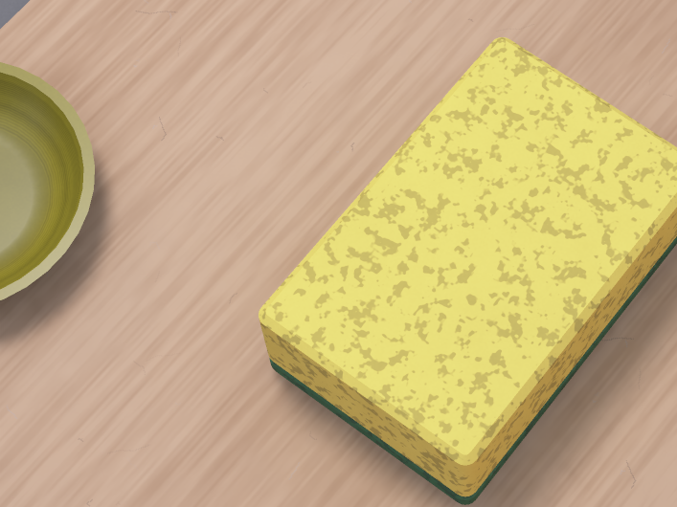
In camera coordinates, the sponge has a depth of 479 mm.
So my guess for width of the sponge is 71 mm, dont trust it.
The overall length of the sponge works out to 108 mm.
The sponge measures 73 mm across.
